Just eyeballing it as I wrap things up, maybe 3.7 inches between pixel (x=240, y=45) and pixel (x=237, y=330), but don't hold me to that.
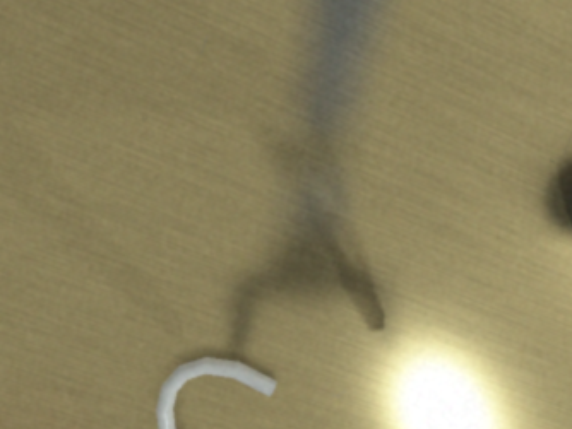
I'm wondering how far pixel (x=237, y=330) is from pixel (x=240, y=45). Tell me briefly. It's about 4.4 inches.
